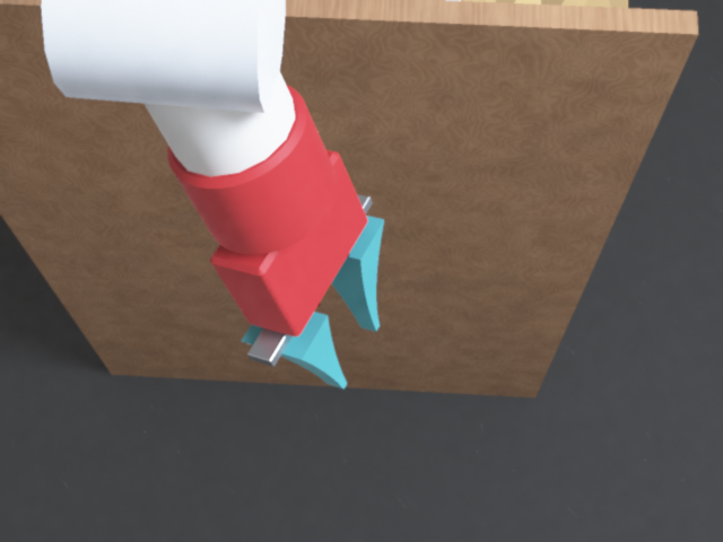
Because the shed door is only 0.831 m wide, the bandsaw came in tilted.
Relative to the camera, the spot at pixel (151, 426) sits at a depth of 1.641 m.
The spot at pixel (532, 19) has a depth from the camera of 0.824 m.
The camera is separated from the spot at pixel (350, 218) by 0.602 m.
